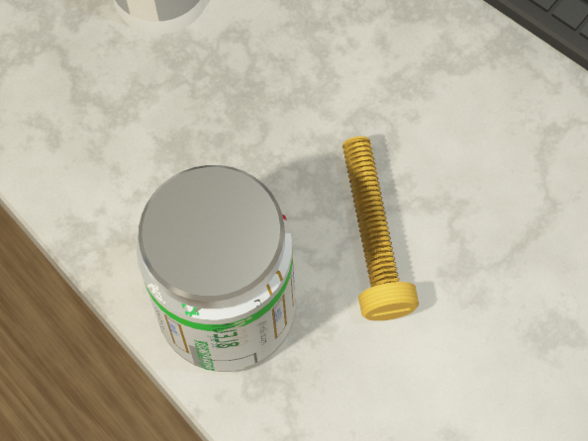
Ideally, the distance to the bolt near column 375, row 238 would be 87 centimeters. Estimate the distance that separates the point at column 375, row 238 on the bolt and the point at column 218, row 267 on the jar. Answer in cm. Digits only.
12.9
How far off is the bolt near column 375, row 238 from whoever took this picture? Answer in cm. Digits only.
78
